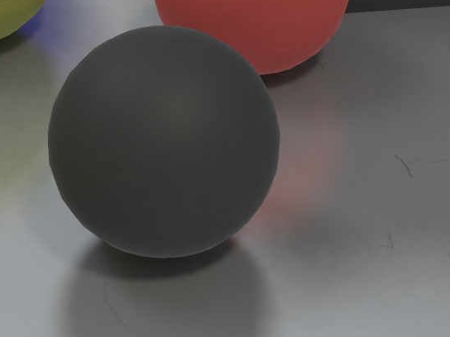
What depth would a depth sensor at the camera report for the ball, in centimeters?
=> 27.3 centimeters
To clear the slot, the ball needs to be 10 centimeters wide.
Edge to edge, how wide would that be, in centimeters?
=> 5.4 centimeters
